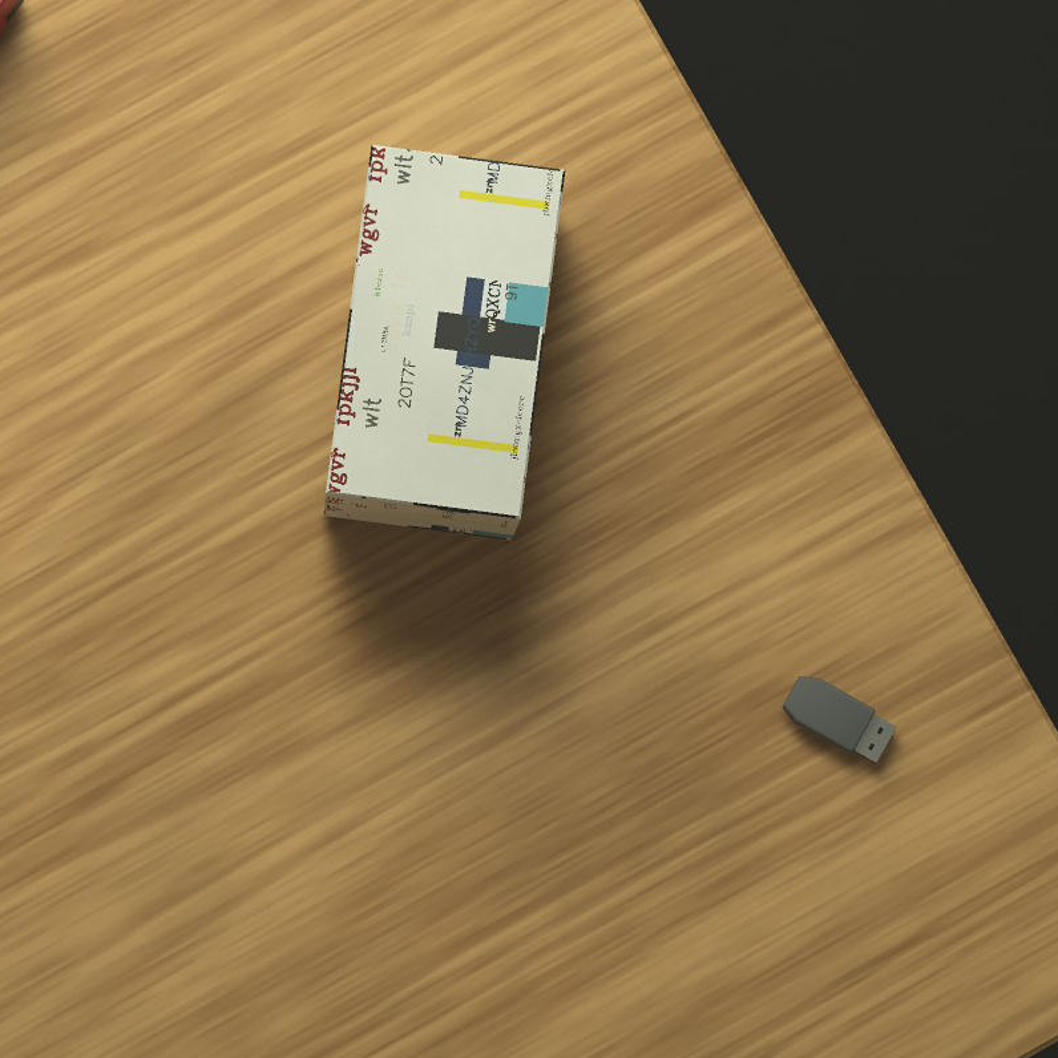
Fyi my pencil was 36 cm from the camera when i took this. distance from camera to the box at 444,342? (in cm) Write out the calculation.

Physical size ≈ 12.5 cm
Endpoints: (420, 528), (468, 158)
Size in pixels = √((468 − 420)² + (528 − 158)²) = 373 px
Focal length ≈ 5720 px
Depth = focal length × physical size ÷ size in pixels = 5720 × 12.5 ÷ 373 = 191.7 cm
